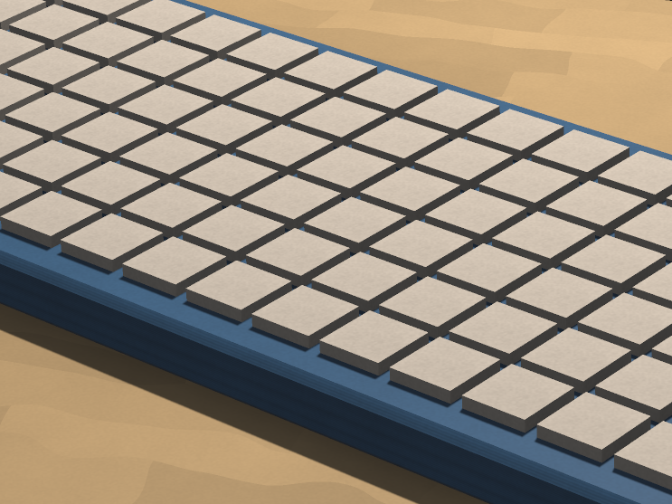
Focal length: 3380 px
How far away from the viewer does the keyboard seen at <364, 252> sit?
About 73.9 cm
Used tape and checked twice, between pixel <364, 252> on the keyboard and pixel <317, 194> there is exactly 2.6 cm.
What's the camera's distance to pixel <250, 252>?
About 76.4 cm
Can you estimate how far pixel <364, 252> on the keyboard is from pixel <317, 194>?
2.6 cm
